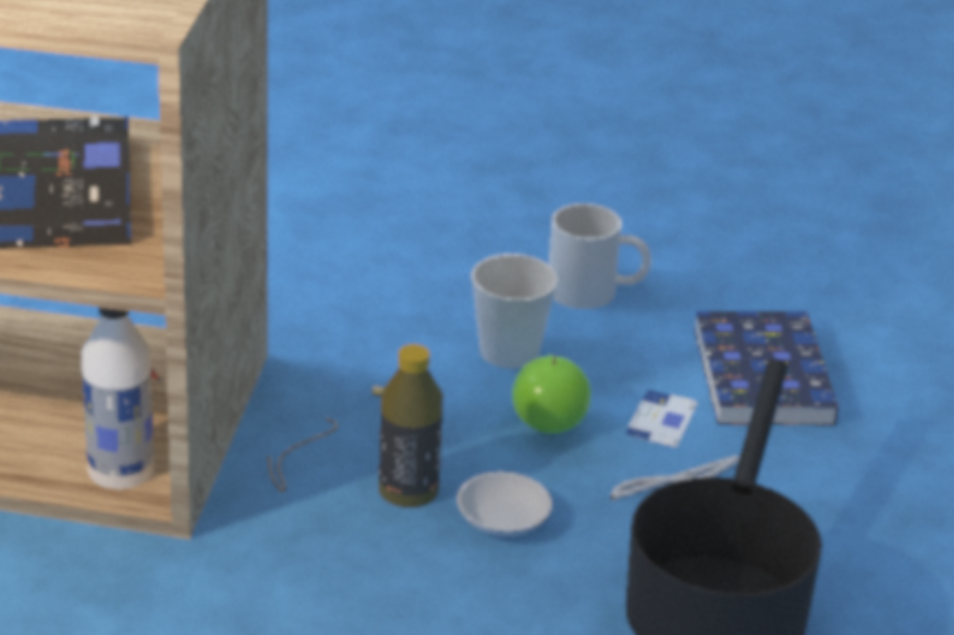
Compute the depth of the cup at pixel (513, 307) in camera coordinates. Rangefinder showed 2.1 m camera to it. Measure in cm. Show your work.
Distance from the camera = 210.0 cm (your figure)
No estimate is needed, so the answer is 210.0 cm.
